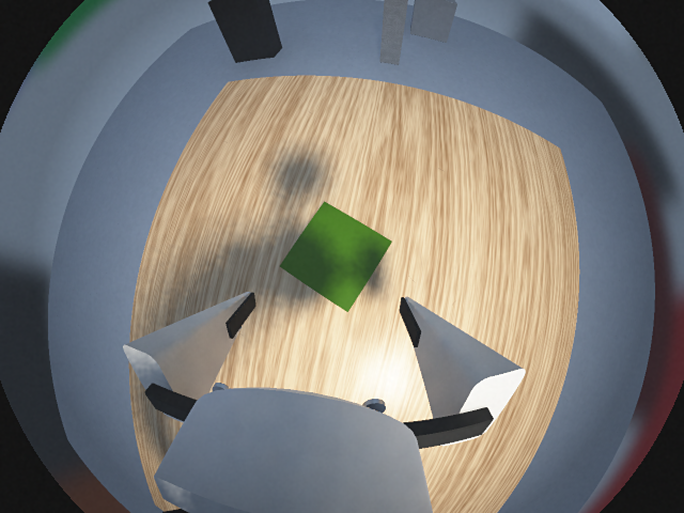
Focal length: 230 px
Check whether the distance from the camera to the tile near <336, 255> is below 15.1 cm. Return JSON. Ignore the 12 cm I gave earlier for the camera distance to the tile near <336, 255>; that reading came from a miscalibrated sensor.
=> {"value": false}
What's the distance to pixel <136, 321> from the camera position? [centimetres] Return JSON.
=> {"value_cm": 20.1}
